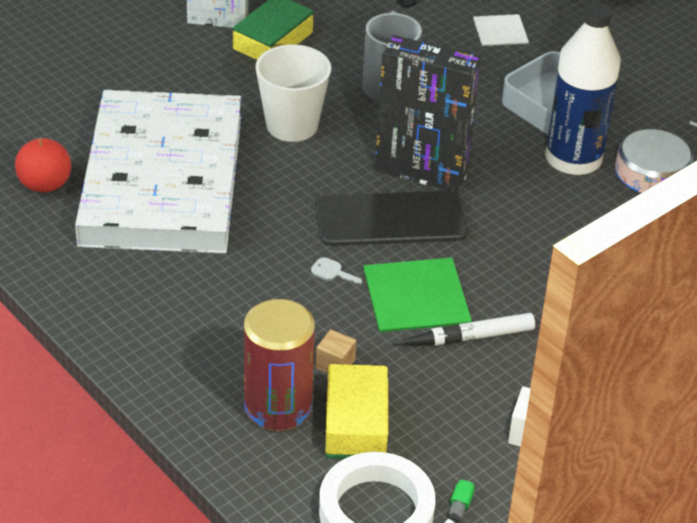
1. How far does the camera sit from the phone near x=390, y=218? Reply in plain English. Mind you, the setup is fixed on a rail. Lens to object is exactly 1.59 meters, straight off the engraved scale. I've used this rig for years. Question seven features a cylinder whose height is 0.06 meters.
In camera coordinates, the phone near x=390, y=218 has a depth of 1.59 meters.
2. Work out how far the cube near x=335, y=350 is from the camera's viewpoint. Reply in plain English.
The distance from the camera to the cube near x=335, y=350 is 1.44 meters.
